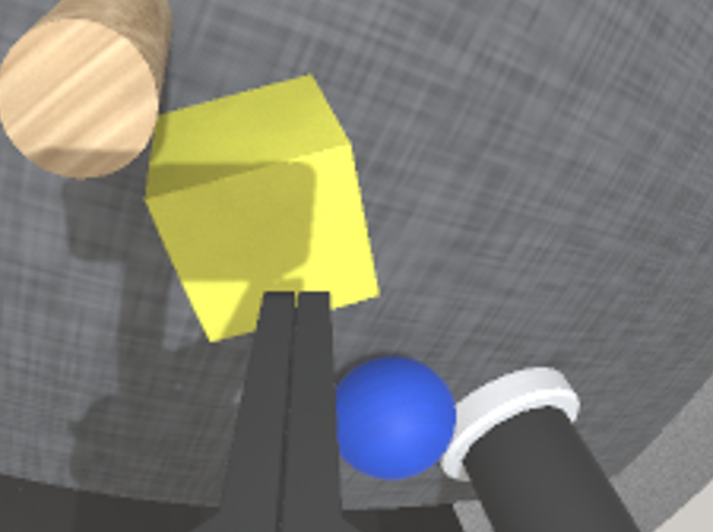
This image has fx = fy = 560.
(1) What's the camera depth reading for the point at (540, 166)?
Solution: Close to 0.217 m.
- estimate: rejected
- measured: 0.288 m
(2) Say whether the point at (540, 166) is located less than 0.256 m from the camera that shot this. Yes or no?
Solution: No
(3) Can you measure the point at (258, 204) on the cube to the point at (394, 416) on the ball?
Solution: Straight line: 0.161 m.
